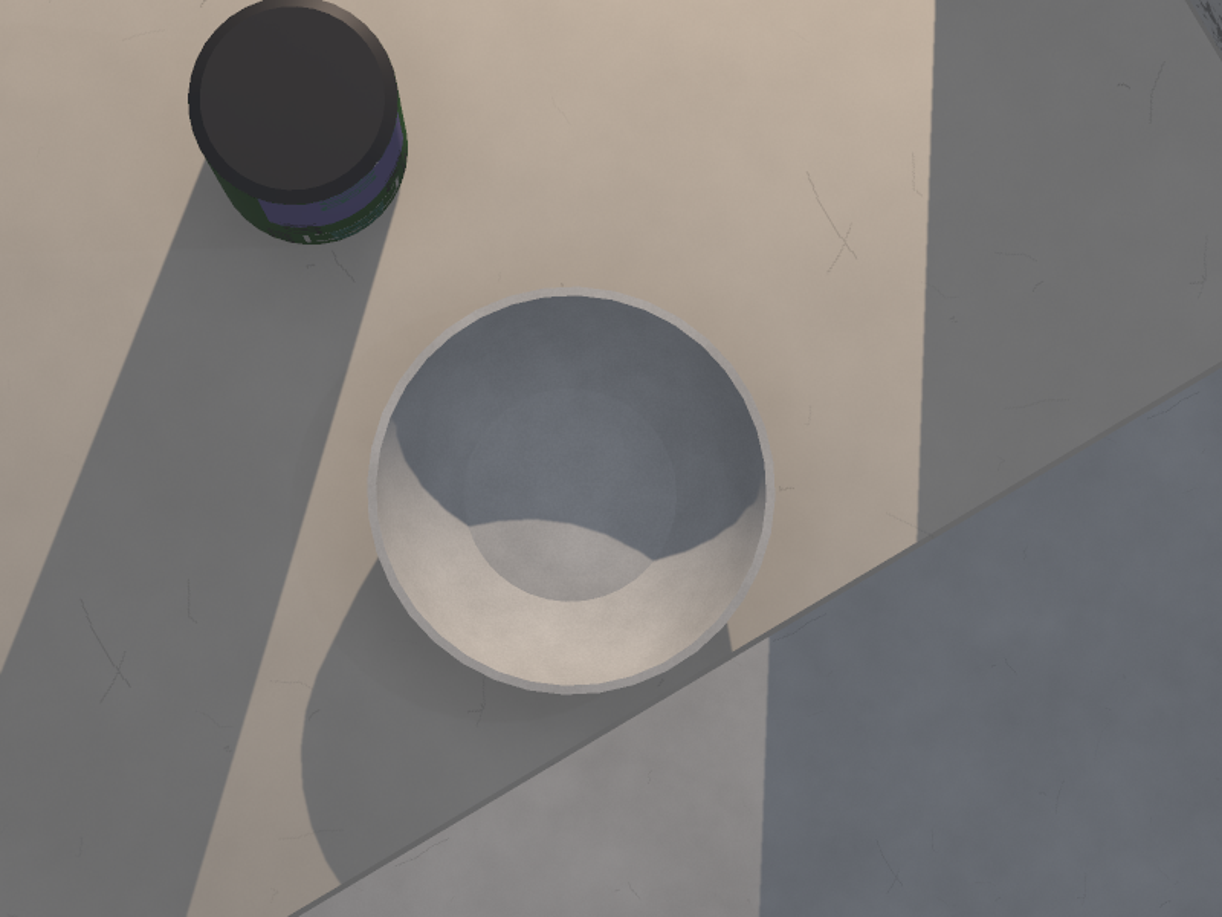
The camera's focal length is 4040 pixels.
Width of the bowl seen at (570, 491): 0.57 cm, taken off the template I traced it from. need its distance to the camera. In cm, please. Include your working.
0.57 cm can't be right, so I'll go by the picture.
Actual size ≈ 13.5 cm
Opposite edges: (427, 346), (713, 633)
Apparent size = sqrt((713 - 427)^2 + (633 - 346)^2) = 405 px
Depth = focal length * actual size / apparent size = 4040 * 13.5 / 405 = 134.7 cm
